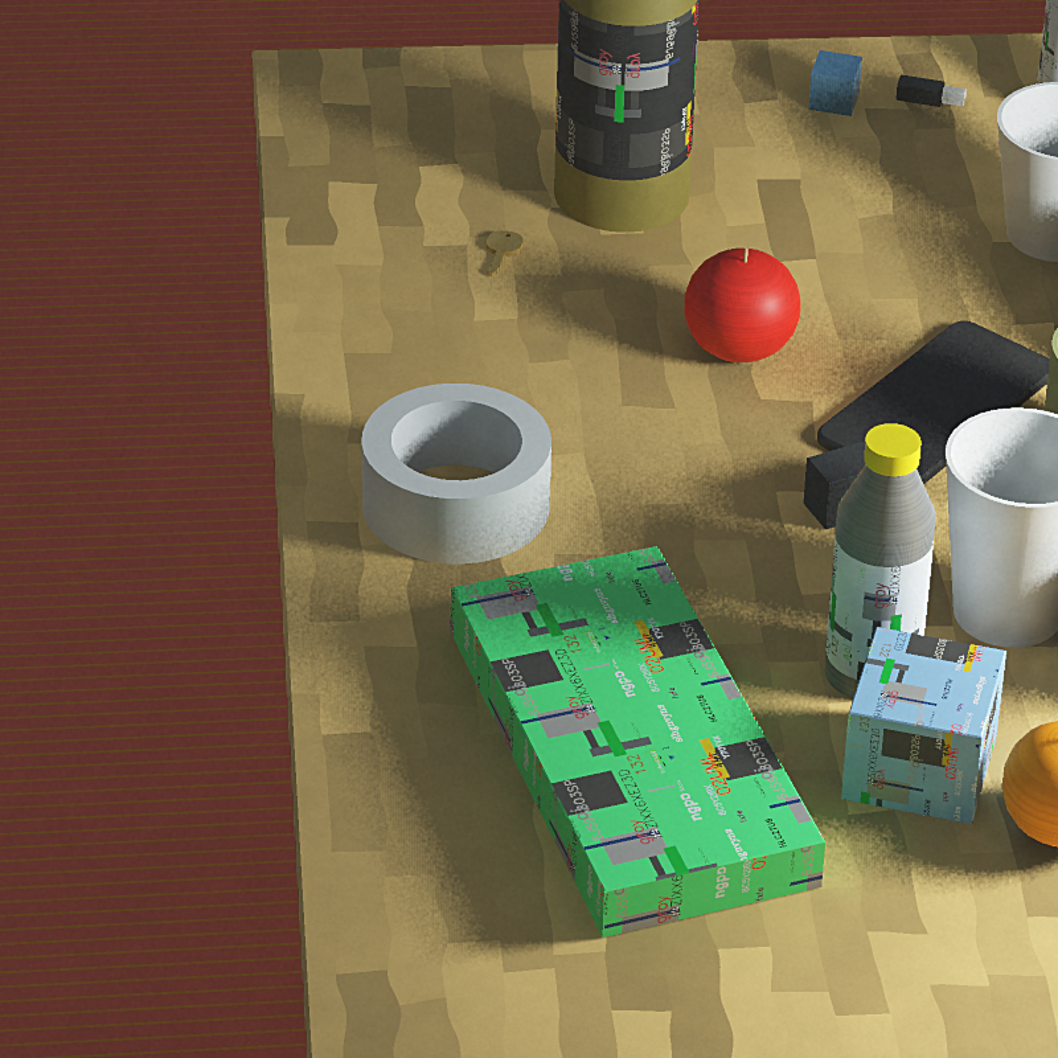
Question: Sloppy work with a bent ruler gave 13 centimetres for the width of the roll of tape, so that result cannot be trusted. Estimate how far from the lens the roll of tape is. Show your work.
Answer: Physical size: about 10.7 cm
Opposite edges: (363, 473), (549, 473)
Apparent size = 549 - 363 = 186 px
Focal length: about 4180 px
Distance from the camera = focal length * physical size / apparent size = 4180 * 10.7 / 186 = 240.5 cm
